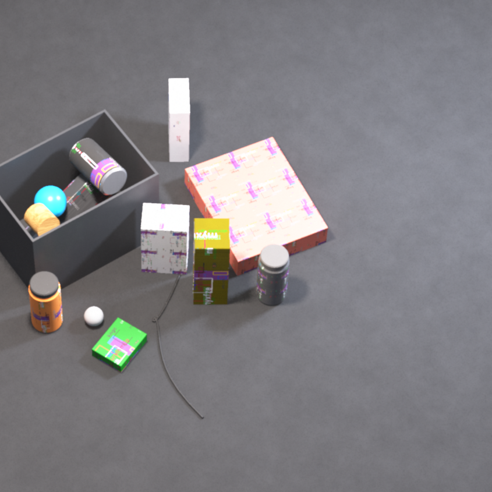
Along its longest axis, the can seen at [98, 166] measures 0.13 m.
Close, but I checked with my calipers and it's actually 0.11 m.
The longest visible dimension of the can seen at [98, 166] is 0.11 m.
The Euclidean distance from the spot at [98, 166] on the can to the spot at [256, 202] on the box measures 0.3 m.
